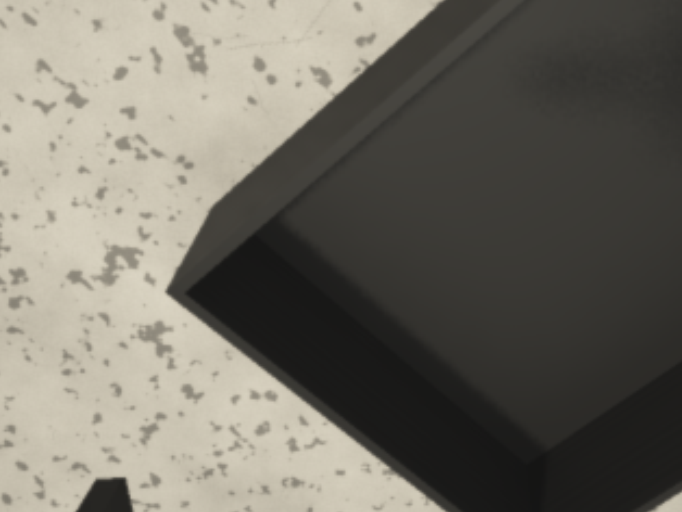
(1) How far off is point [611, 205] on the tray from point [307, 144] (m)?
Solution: 0.098
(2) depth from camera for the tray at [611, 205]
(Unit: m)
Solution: 0.252
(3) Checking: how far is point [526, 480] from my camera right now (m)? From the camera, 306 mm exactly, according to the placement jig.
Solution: 0.306
